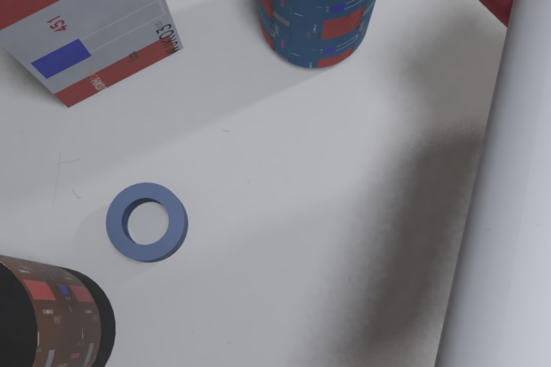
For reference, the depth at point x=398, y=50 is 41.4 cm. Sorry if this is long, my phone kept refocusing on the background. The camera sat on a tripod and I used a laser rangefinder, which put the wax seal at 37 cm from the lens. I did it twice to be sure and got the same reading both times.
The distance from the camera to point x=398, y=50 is 41.4 cm.
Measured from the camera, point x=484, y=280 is 16.2 cm away.
